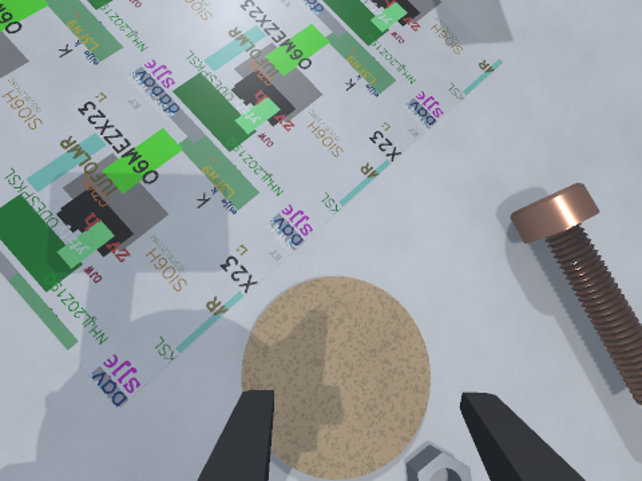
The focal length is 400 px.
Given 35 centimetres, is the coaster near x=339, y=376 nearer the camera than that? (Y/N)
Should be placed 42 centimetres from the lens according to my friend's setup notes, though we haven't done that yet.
Y
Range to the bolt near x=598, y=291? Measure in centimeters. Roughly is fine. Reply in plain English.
The range from the camera to the bolt near x=598, y=291 is 21 centimetres.
